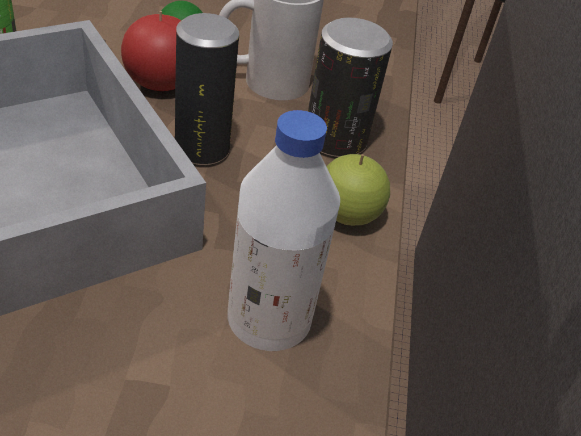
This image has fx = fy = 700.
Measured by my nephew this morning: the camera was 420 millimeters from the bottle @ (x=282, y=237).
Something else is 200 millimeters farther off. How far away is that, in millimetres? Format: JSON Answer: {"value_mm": 620}
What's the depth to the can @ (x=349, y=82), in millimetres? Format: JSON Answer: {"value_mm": 606}
